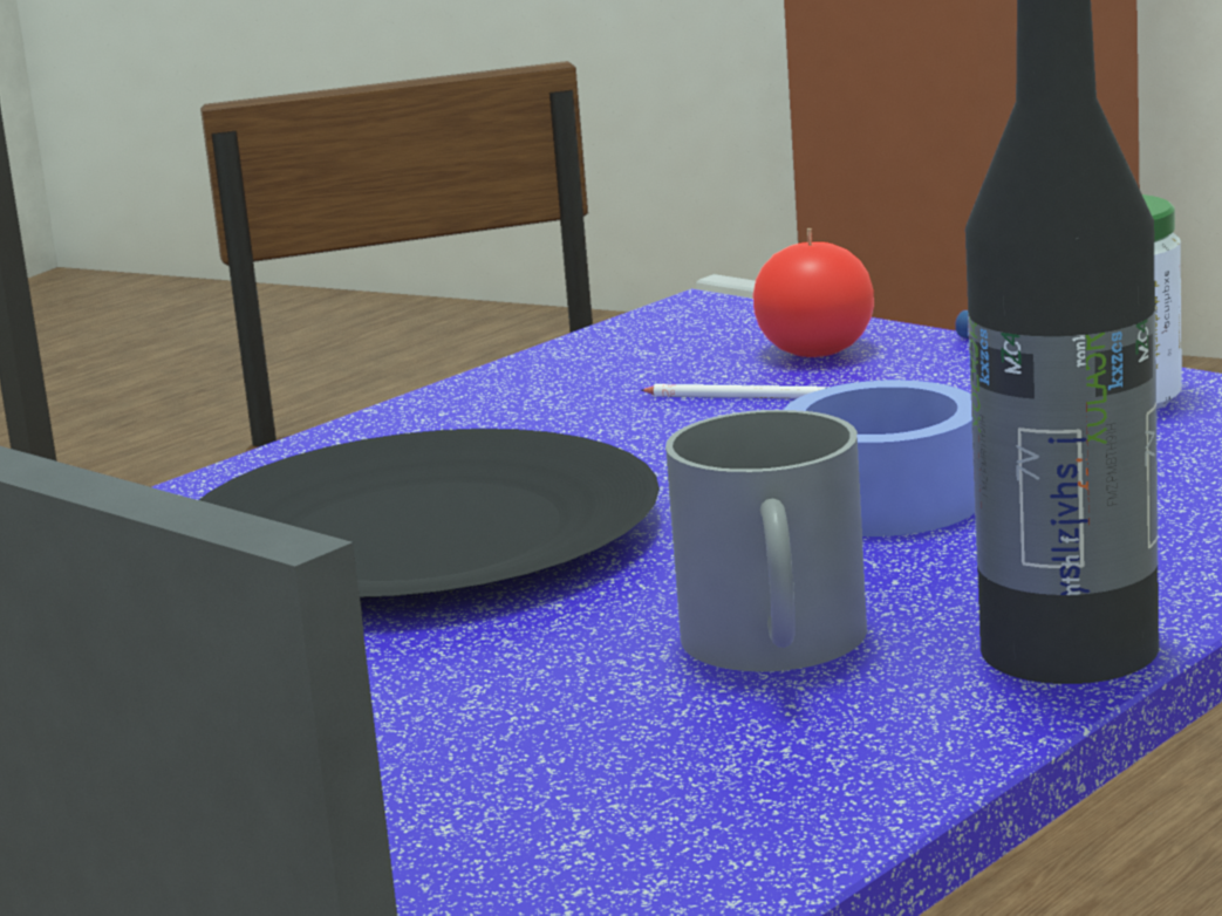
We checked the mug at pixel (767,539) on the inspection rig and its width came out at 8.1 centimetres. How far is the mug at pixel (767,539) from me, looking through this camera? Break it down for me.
Real span ≈ 8.1 cm, as given
Opposite edges: (673, 546), (862, 535)
Apparent span = √((862 - 673)² + (546 - 535)²) = 189 px
Focal length ≈ 2540 px
Depth = focal length × real span / apparent span = 2540 × 8.1 / 189 = 108.9 cm
